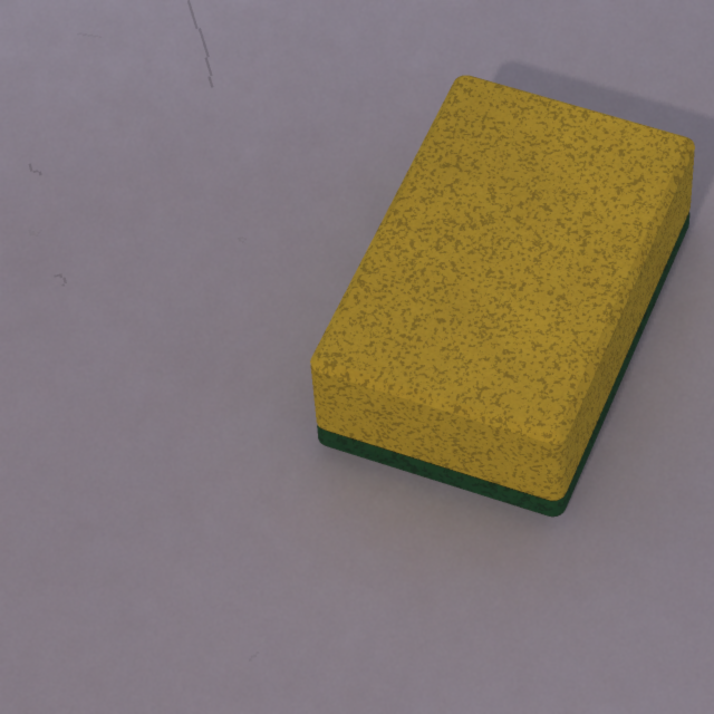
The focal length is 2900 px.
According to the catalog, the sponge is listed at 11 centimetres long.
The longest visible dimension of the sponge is 11 centimetres.
